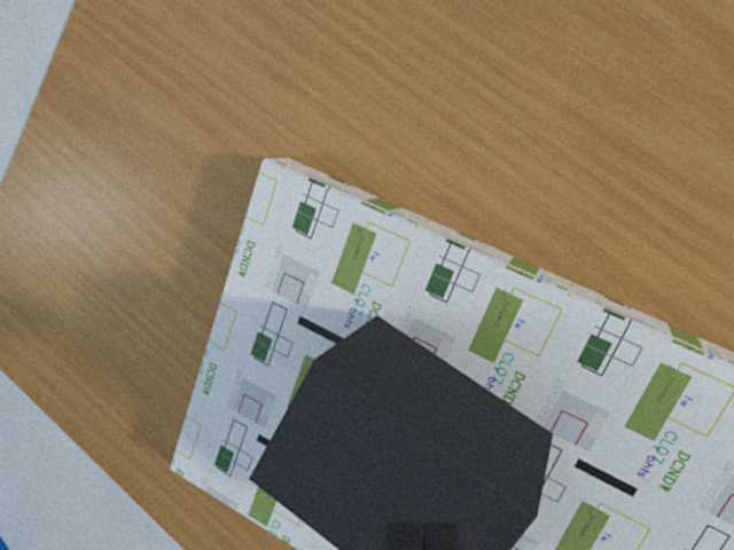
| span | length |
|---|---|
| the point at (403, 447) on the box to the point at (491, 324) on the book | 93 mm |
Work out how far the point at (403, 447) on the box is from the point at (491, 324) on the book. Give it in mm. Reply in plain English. A straight line from the point at (403, 447) on the box to the point at (491, 324) on the book would be 93 mm long.
